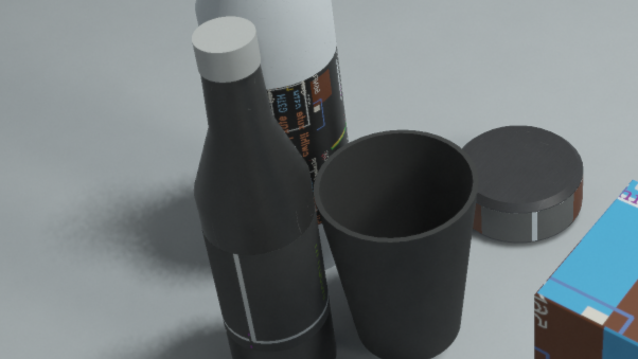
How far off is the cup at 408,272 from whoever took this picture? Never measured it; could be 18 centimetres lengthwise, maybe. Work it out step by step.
True span ~ 12.9 cm
Endpoints: (375, 353), (402, 131)
Span in the image = sqrt((402 - 375)**2 + (353 - 131)**2) = 224 px
Focal length ~ 1140 px
Distance = focal length * true span / span in the image = 1140 * 12.9 / 224 = 65.7 cm
